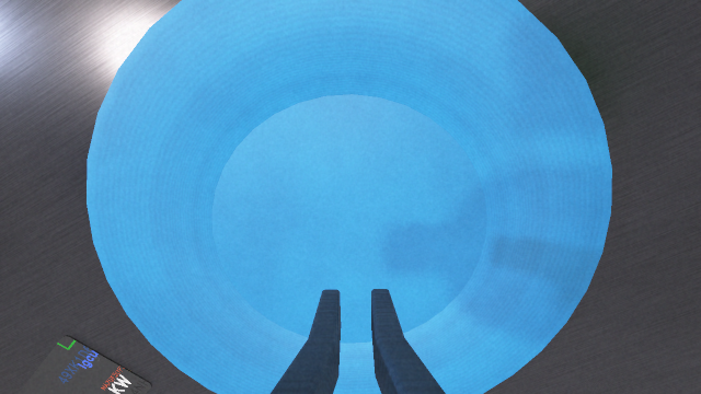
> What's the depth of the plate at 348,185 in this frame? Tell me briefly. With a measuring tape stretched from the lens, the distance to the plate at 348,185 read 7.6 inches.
7.6 inches, going by the figure you gave.
